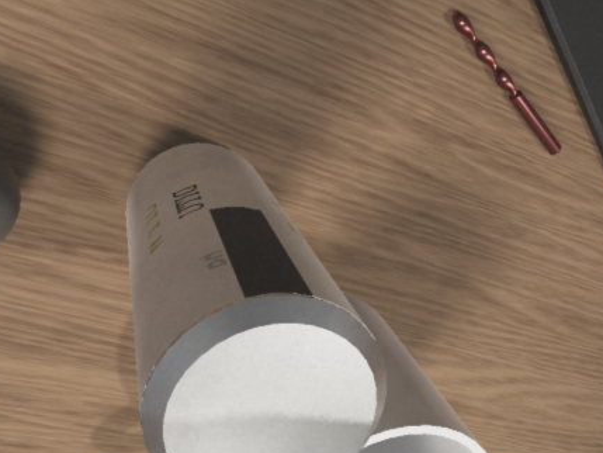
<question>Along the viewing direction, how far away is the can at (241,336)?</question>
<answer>12.5 centimetres</answer>
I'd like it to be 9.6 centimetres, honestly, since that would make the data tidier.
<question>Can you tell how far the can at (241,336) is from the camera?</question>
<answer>12.5 centimetres</answer>
